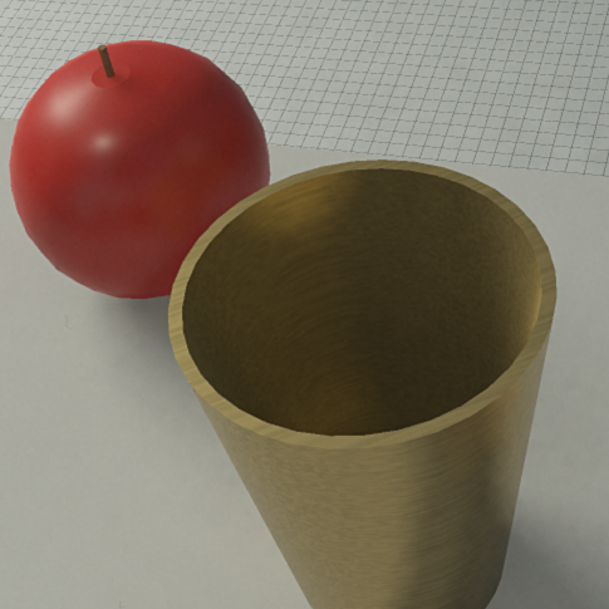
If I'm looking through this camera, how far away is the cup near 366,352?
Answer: approximately 12.8 inches
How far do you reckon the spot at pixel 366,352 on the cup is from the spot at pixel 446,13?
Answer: approximately 65.6 inches
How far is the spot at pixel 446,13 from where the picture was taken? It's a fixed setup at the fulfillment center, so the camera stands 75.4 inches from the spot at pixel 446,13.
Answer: 75.4 inches
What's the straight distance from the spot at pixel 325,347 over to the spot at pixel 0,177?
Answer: approximately 8 inches
